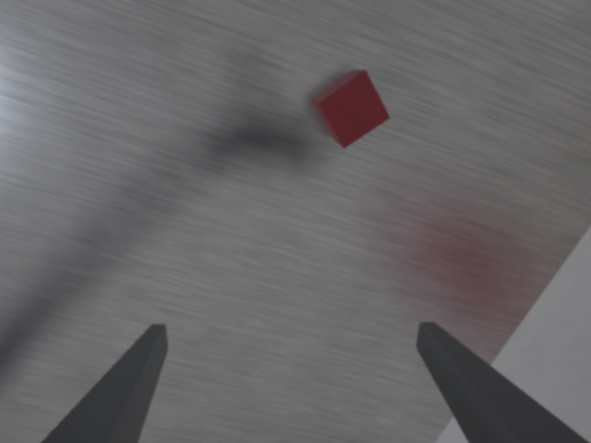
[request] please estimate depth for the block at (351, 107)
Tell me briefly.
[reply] Its depth is about 8.6 inches.
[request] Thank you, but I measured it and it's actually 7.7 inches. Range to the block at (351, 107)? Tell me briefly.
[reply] Based on your figure, 7.7 inches.
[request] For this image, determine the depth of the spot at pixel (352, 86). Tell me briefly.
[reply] That's 7.6 inches.
